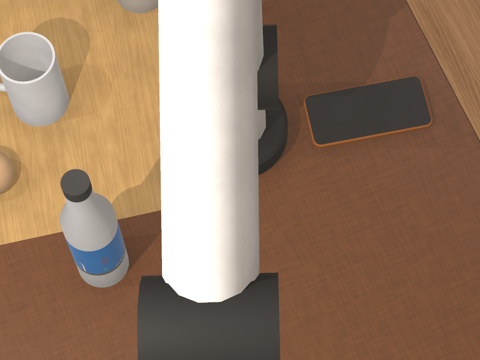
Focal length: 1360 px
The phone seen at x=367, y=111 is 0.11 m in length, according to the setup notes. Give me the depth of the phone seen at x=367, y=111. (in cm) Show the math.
Physical span = 11.0 cm (from the question)
Opposite edges: (307, 123), (427, 100)
Span in pixels = sqrt((427 - 307)^2 + (123 - 100)^2) = 122 px
Depth = focal length * physical span / span in pixels = 1360 * 11.0 / 122 = 122.6 cm
